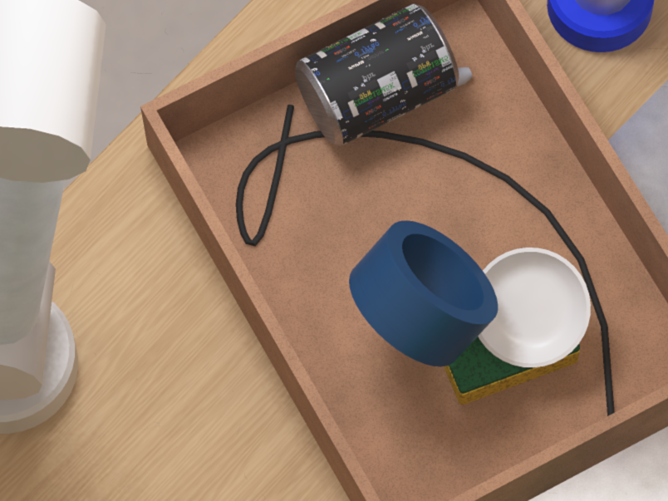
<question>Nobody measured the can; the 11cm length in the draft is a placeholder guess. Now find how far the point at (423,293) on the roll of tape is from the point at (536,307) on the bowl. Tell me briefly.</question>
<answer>Approximately 13cm.</answer>
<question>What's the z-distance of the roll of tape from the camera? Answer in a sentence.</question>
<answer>That's 233cm.</answer>
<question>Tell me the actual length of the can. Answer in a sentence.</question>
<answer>It measures roughly 12cm.</answer>
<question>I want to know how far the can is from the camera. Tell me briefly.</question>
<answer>246cm from the camera.</answer>
